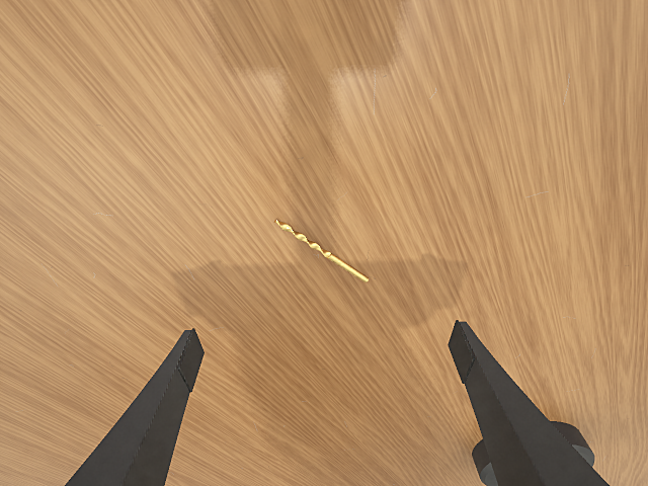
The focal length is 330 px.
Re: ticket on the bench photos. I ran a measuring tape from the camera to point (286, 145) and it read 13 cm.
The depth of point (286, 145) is 13 cm.
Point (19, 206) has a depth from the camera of 14.3 cm.
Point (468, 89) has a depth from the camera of 12 cm.
